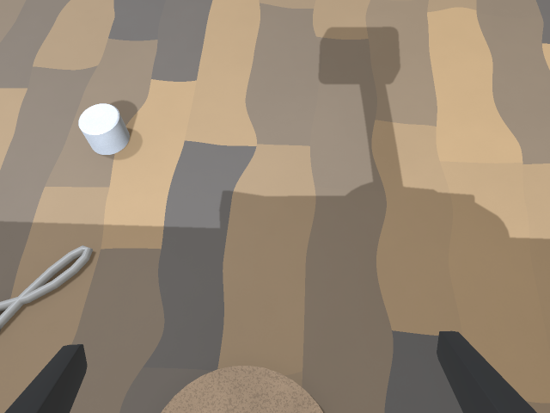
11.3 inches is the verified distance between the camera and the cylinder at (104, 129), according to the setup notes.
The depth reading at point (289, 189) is 11.2 inches.
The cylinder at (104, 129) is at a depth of 11.3 inches.
